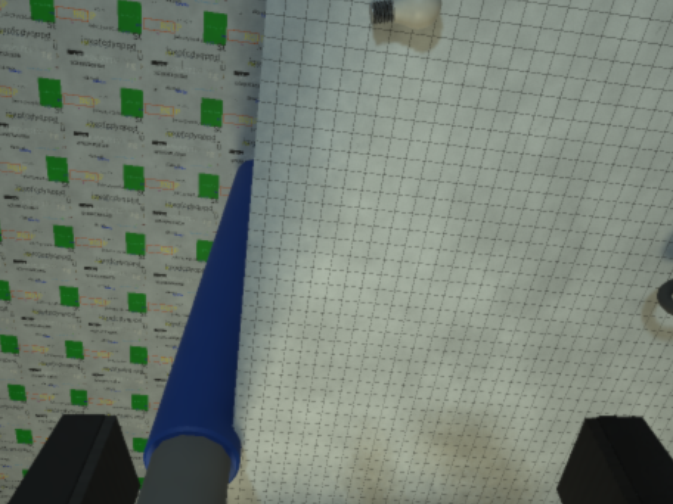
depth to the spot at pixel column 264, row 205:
39.4 centimeters
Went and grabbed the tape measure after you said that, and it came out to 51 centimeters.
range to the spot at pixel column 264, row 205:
51 centimeters
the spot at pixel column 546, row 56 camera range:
46.5 centimeters
